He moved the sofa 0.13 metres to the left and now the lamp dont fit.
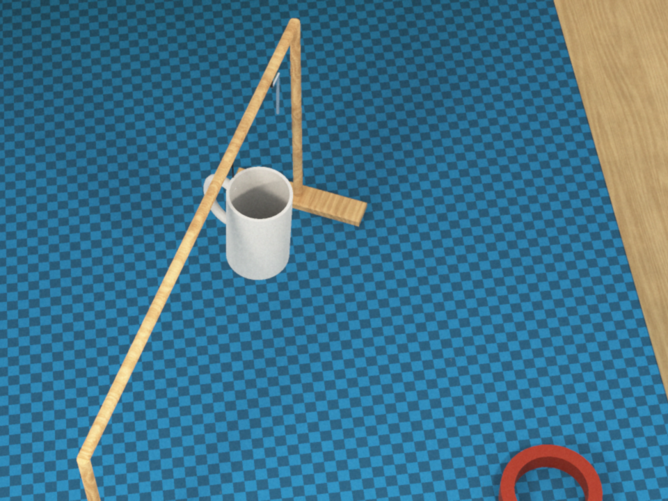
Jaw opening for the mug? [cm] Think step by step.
Distance ≈ 157.6 cm
Opposite edges: (221, 221), (290, 225)
Apparent span = √((290 - 221)² + (225 - 221)²) = 69 px
Focal length ≈ 1600 px
Real span = distance × apparent span / focal length = 157.6 × 69 / 1600 = 6.8 cm
